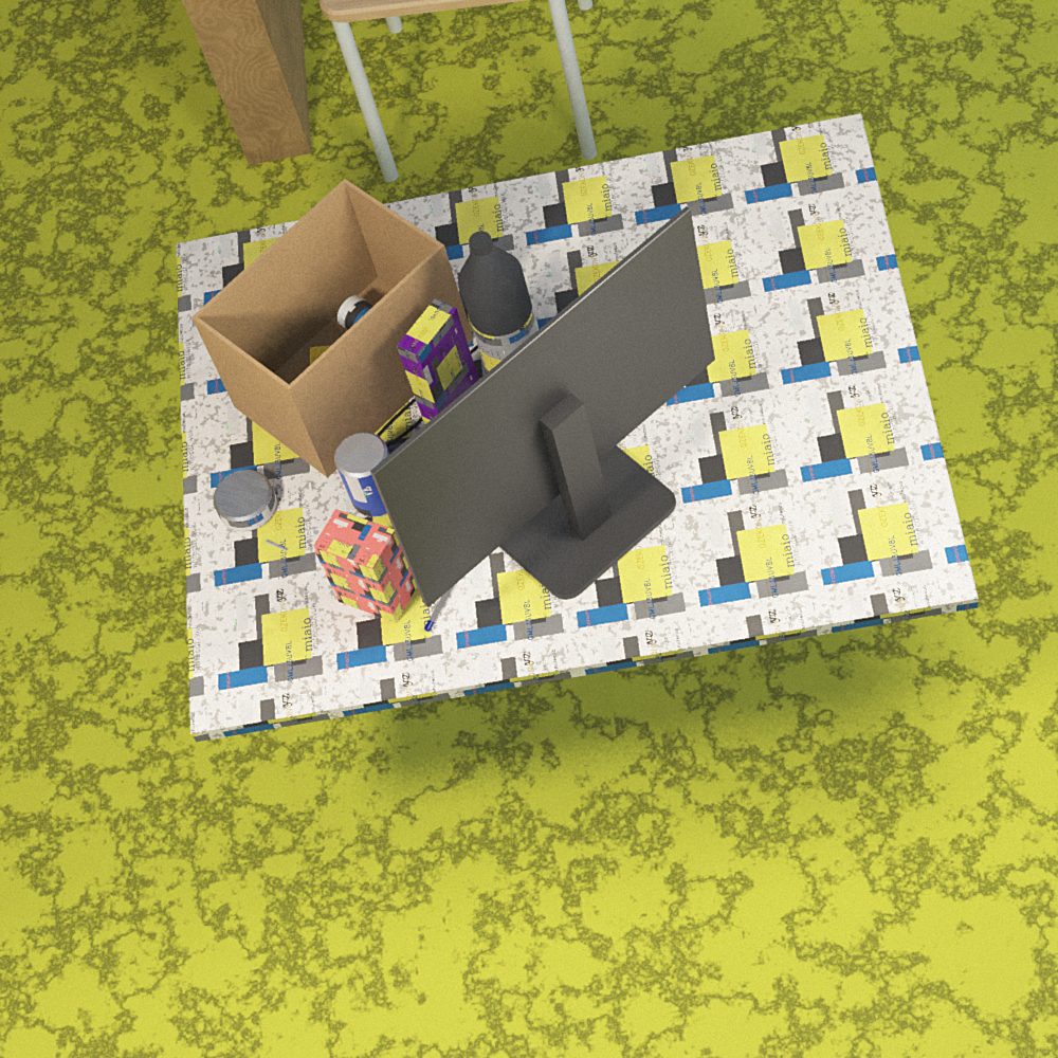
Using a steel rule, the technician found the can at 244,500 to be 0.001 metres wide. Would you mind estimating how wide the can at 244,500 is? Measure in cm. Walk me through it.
0.001 metres can't be right, so I'll go by the picture.
Depth ≈ 327.0 cm
Edge pixels: (218, 513), (271, 487)
Size in pixels = √((271 − 218)² + (513 − 487)²) = 59 px
Focal length ≈ 2350 px
True size = depth × size in pixels ÷ focal length = 327.0 × 59 ÷ 2350 = 8.2 cm
